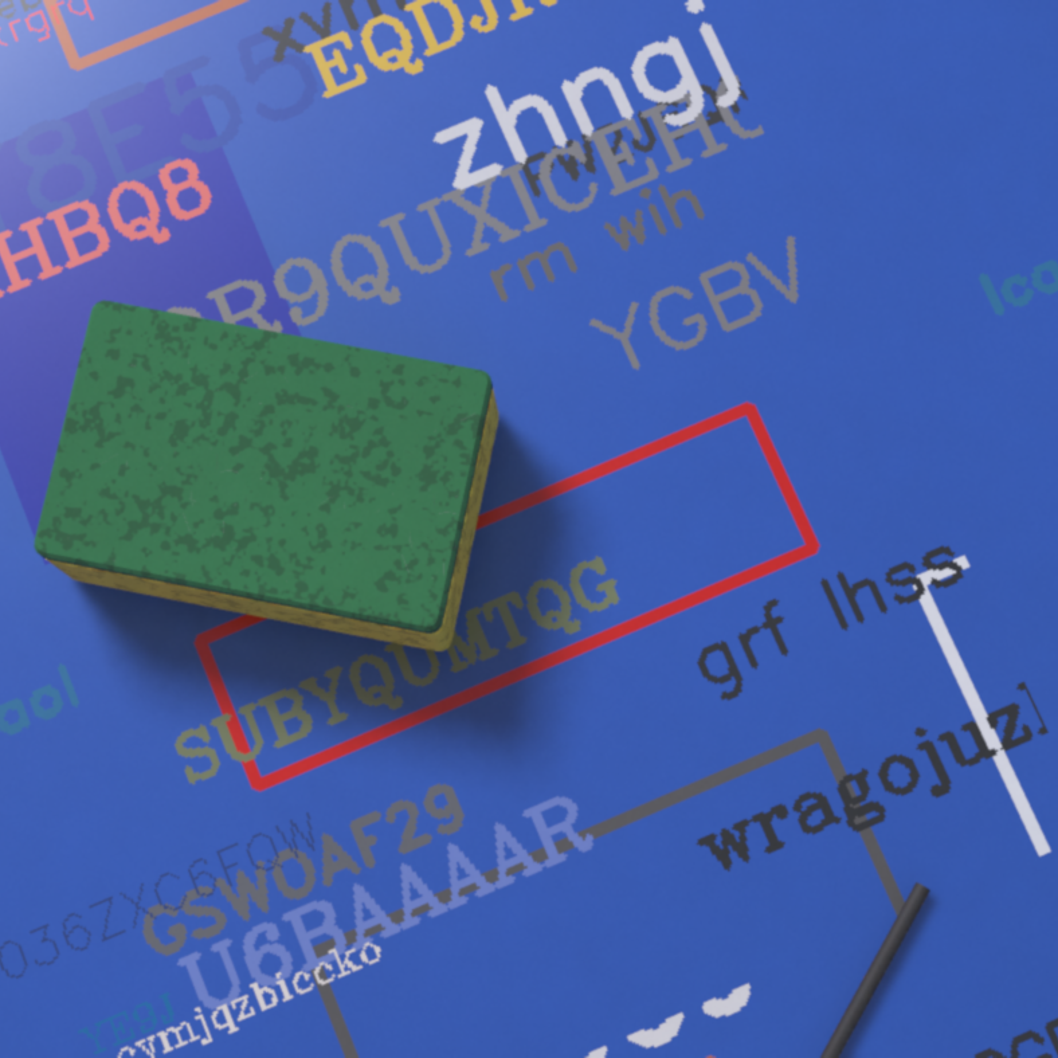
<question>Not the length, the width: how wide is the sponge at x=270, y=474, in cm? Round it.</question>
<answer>7 centimetres</answer>
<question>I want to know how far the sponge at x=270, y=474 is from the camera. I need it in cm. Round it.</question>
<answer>57 centimetres</answer>
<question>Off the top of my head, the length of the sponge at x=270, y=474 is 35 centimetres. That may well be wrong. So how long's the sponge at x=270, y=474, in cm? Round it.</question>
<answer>11 centimetres</answer>
